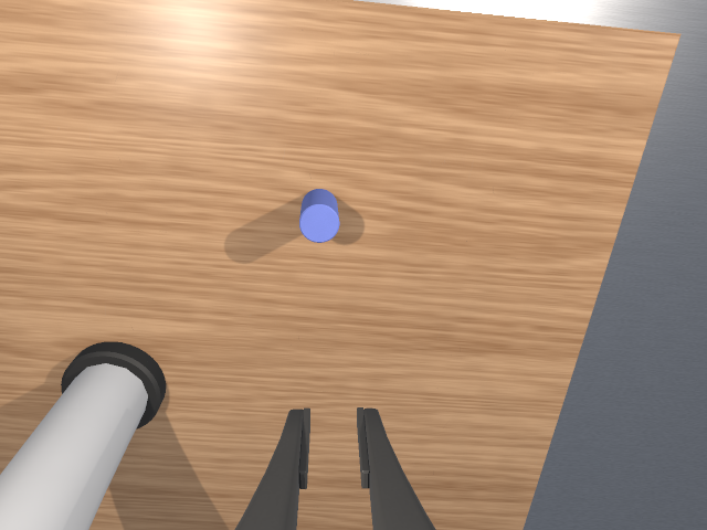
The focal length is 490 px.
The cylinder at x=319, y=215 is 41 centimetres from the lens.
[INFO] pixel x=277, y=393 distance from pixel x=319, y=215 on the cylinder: 23.2 centimetres.
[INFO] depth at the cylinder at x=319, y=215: 41 centimetres.
